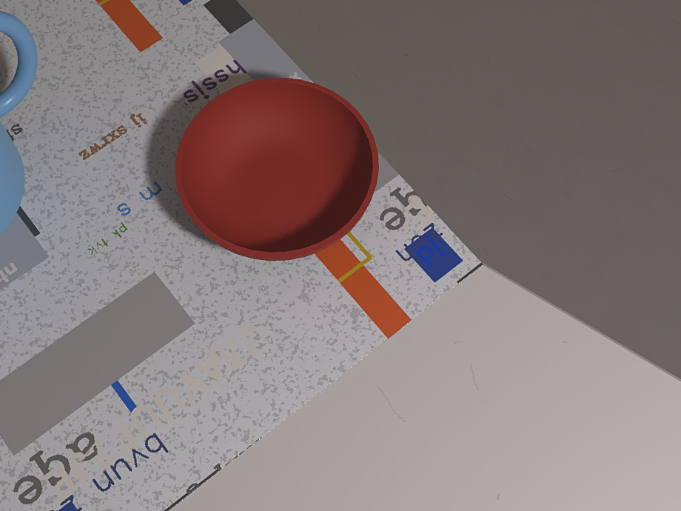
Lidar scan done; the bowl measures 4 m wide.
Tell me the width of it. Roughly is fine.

It looks closer to 4 inches, so I'd double-check that 4 m.

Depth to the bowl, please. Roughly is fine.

21 inches

